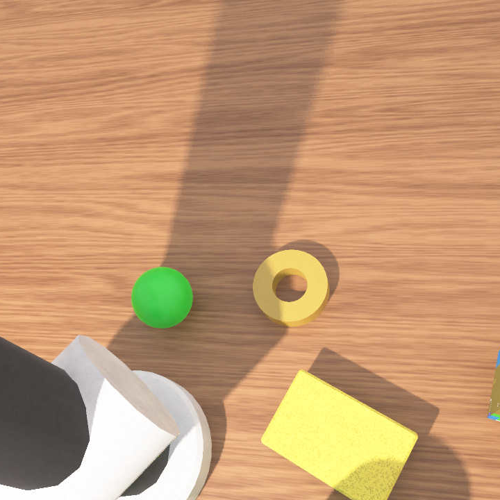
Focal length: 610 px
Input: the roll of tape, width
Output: about 0.07 m
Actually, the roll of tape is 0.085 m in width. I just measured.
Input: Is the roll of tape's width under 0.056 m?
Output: no
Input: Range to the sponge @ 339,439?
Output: about 0.576 m
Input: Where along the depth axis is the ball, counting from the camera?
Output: about 0.648 m
